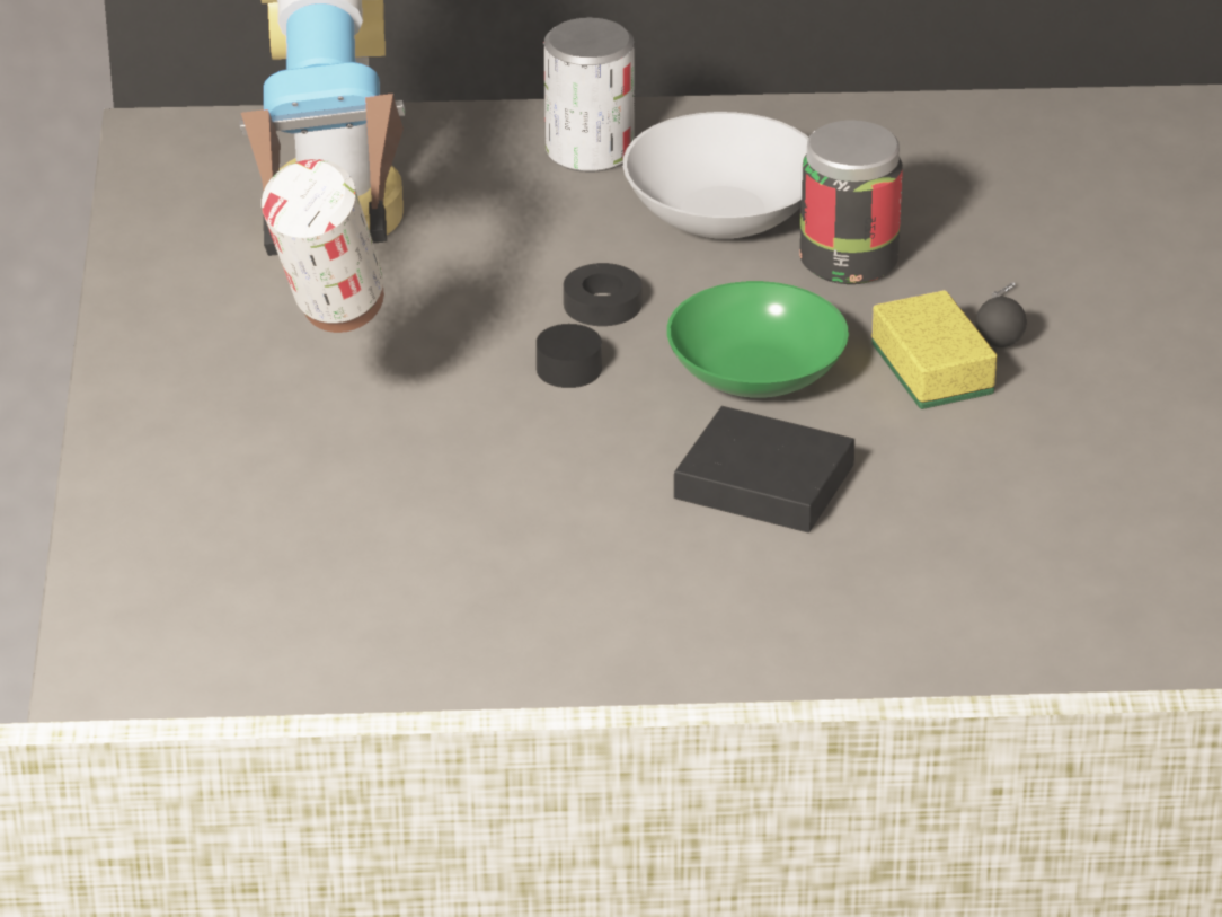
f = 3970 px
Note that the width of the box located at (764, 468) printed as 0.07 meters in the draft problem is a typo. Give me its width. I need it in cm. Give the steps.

Depth ≈ 292.9 cm
Edge pixels: (690, 449), (838, 487)
Size in pixels = √((838 − 690)² + (487 − 449)²) = 153 px
Actual size = depth × size in pixels / focal length = 292.9 × 153 / 3970 = 11.3 cm
